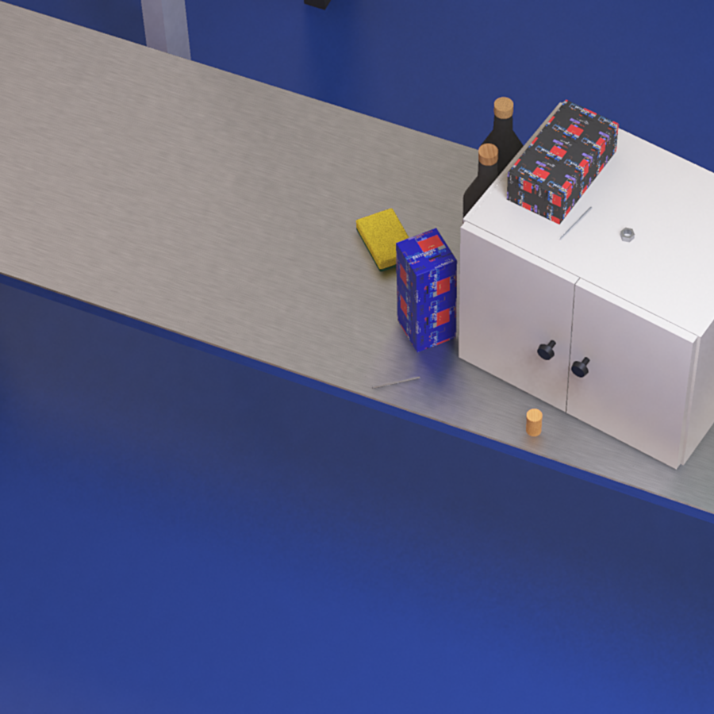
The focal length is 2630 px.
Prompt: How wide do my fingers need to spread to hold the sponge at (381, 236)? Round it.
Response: about 7 centimeters

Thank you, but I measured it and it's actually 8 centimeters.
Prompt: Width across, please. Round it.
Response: 8 centimeters

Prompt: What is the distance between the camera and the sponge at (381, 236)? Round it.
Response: about 492 centimeters

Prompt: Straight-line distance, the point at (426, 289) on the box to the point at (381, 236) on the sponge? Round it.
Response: about 30 centimeters

